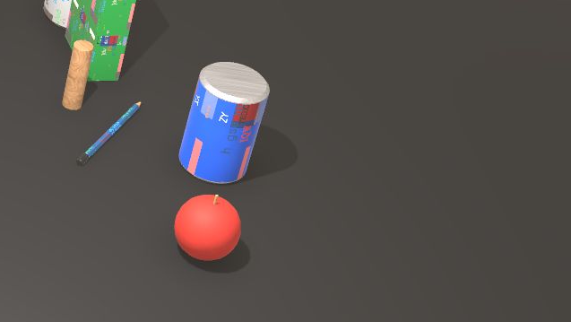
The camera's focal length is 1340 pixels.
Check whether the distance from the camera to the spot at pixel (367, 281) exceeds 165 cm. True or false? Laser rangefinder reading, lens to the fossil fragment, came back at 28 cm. False.
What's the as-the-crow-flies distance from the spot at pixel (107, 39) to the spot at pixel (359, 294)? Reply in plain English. roughly 41 cm
